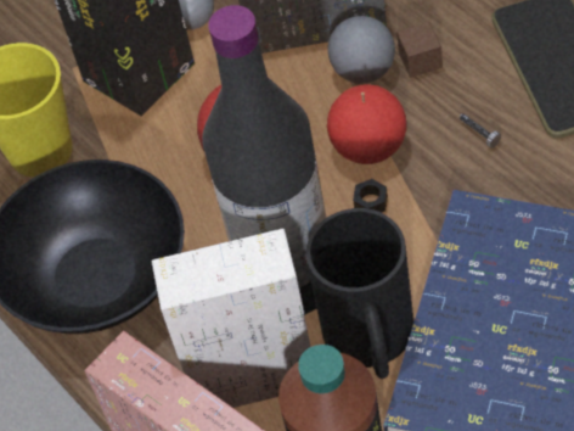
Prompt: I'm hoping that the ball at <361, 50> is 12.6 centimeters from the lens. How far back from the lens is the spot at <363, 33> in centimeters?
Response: About 133.4 centimeters.

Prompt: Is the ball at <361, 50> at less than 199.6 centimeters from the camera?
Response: yes

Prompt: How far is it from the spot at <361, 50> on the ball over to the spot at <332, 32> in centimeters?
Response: roughly 7.2 centimeters

